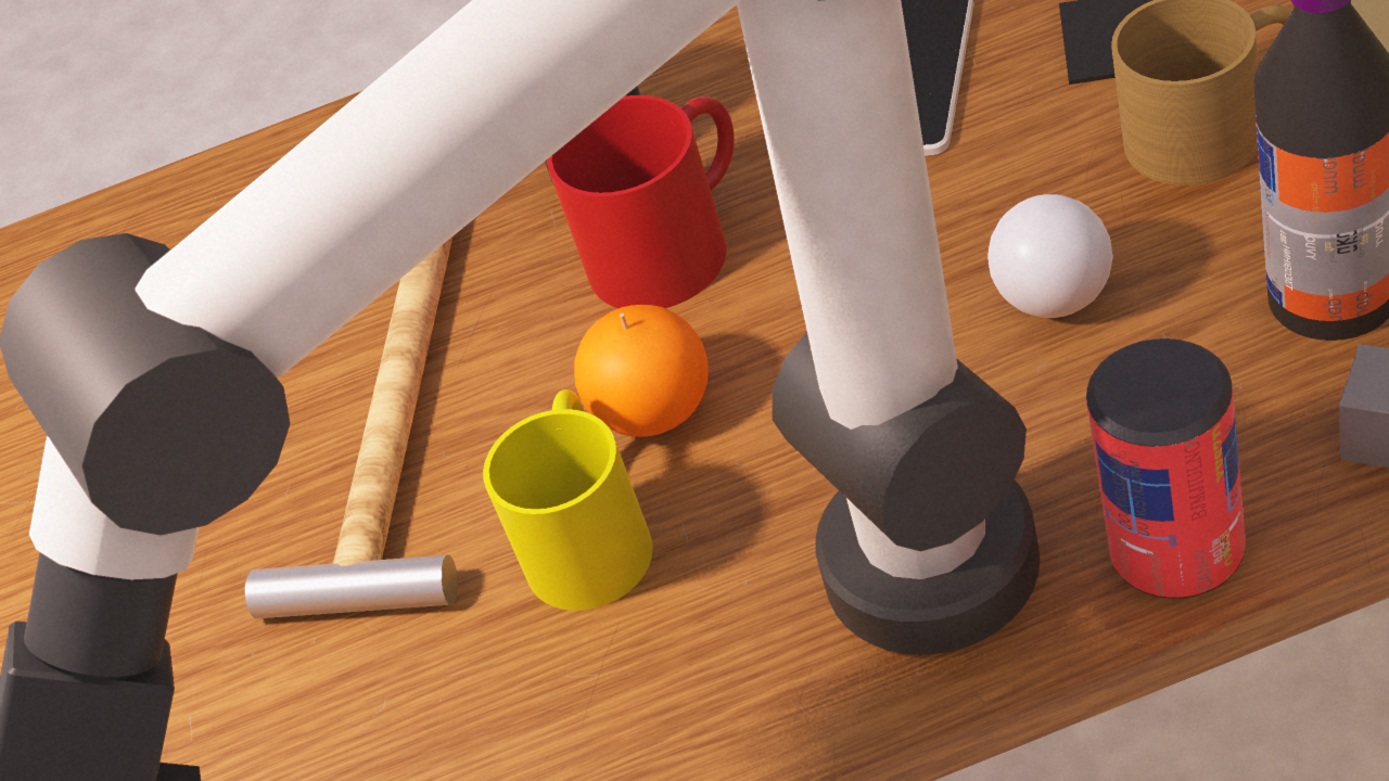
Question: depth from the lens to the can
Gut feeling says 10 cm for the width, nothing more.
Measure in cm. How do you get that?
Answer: Real size: about 6.4 cm
Opposite edges: (1098, 474), (1238, 462)
Apparent size = sqrt((1238 - 1098)^2 + (474 - 462)^2) = 141 px
Focal length: about 2330 px
Distance from the camera = focal length * real size / apparent size = 2330 * 6.4 / 141 = 105.8 cm
